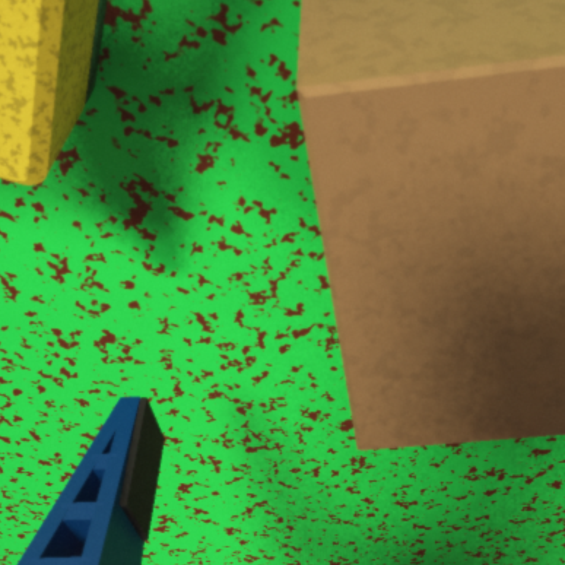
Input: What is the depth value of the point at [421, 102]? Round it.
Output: 7 cm
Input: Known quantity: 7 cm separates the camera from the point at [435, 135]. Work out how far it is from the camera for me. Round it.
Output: 7 cm
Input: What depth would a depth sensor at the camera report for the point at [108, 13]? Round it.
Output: 11 cm
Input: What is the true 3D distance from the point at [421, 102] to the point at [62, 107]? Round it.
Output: 5 cm
